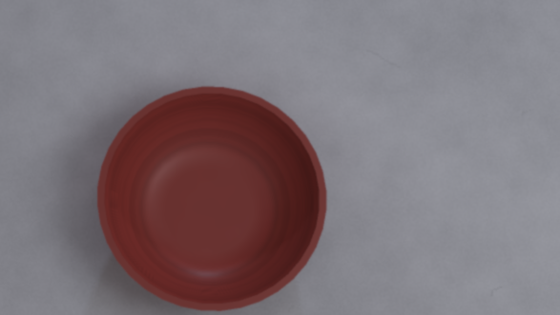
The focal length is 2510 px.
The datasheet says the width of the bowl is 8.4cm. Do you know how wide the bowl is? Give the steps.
Actual size = 8.4 cm (as stated)
So the width is 8.4 cm.
